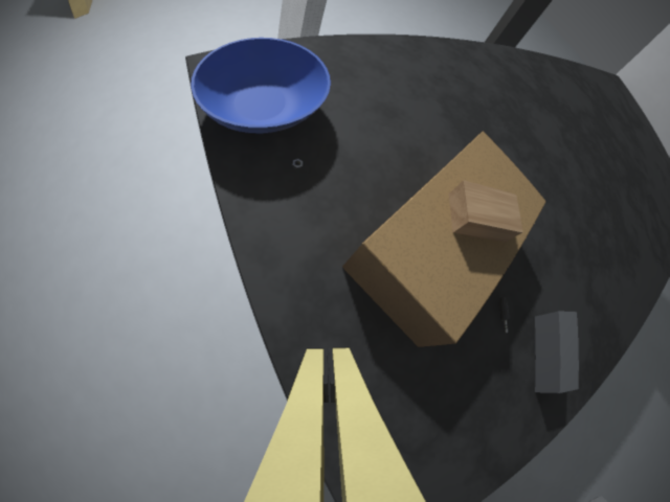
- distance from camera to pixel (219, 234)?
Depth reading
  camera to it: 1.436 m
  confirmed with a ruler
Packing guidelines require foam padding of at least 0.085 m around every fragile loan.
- The stated value is 1.436 m.
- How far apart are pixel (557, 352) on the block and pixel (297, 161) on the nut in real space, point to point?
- Straight line: 0.431 m.
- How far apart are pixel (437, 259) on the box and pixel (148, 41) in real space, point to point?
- 2.573 m
